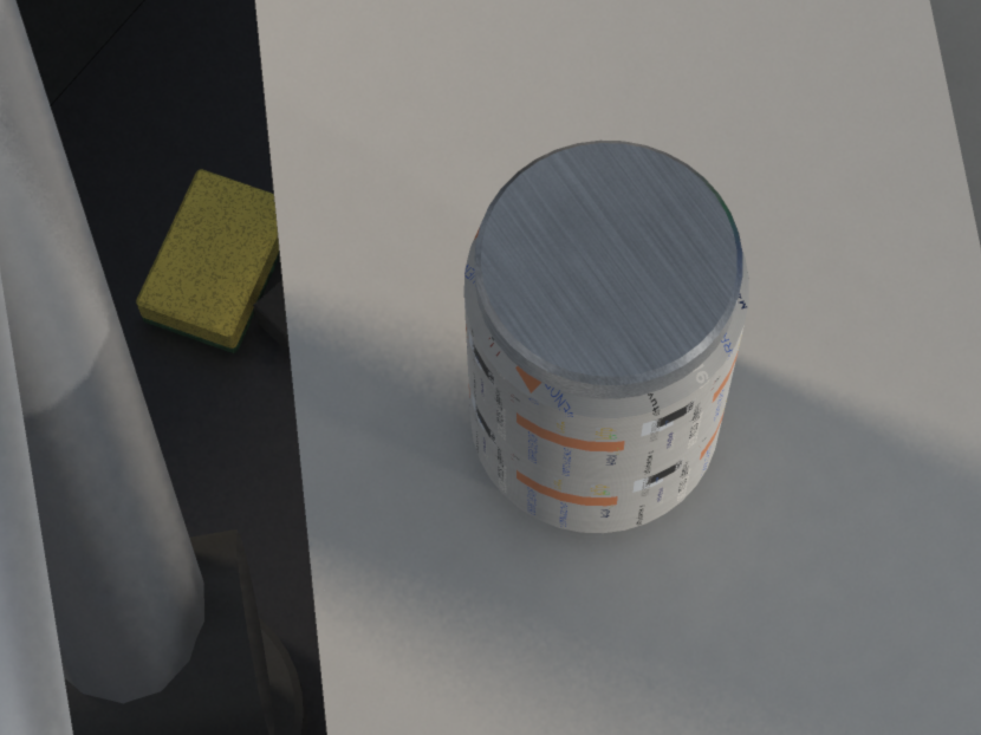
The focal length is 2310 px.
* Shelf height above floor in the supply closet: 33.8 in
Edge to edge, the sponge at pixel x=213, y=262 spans 2.5 in.
